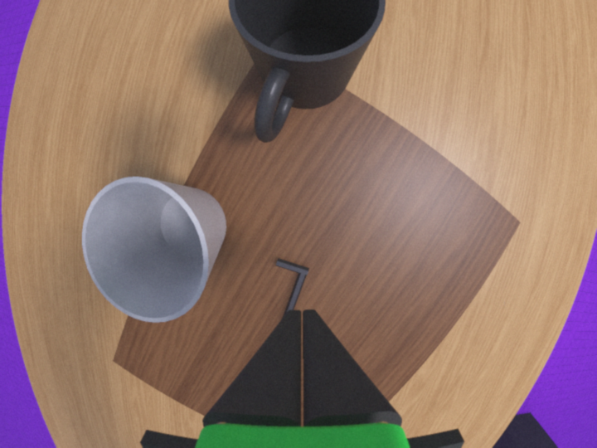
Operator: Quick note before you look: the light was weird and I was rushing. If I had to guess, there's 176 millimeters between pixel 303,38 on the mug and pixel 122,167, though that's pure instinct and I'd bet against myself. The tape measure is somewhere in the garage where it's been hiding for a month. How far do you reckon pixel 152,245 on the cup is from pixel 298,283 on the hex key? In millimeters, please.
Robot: 126 millimeters
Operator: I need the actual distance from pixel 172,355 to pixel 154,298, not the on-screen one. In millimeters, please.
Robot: 127 millimeters
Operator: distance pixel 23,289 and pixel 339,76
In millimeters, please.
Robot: 429 millimeters
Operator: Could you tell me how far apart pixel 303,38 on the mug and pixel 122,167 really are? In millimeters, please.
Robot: 195 millimeters
